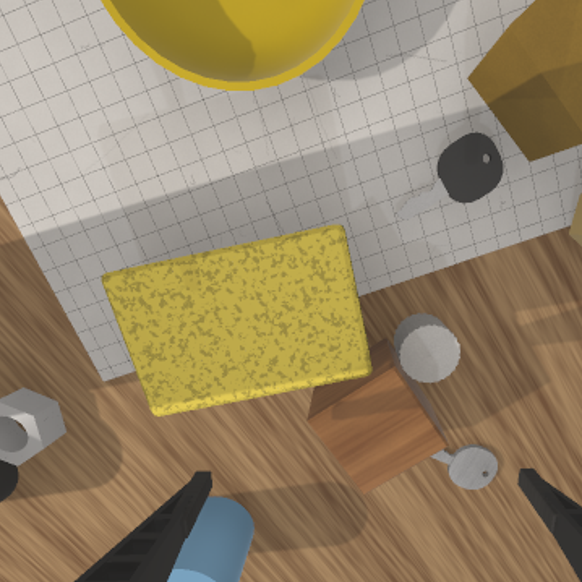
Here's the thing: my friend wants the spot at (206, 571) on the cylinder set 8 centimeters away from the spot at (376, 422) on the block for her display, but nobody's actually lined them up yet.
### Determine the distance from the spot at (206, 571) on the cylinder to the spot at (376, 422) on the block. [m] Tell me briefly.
0.109 m or so.

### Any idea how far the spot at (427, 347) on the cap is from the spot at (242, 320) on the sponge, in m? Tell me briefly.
Around 0.082 m.

